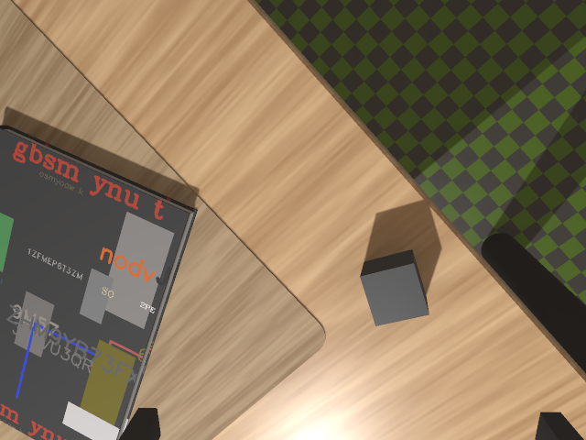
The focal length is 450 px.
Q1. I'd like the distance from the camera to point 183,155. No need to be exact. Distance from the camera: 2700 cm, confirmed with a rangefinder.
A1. About 28 cm, going by the photo. Is 2700 cm a typo?

